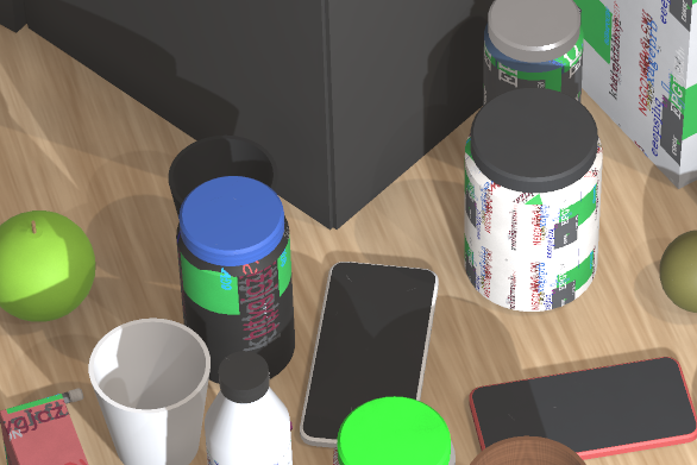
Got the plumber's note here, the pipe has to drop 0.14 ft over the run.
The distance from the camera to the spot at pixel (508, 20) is 8 ft.
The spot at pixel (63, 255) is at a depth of 8 ft.
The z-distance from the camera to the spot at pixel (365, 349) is 8 ft.
